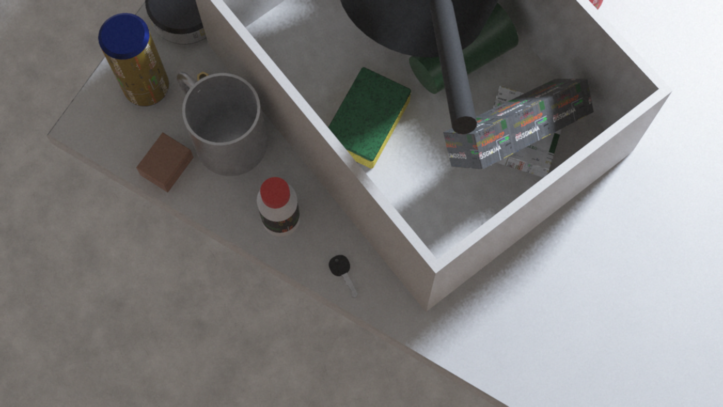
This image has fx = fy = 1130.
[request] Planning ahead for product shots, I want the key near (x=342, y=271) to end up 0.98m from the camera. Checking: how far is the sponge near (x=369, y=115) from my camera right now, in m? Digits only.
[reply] 1.251
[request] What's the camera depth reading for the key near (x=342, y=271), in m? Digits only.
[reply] 1.228
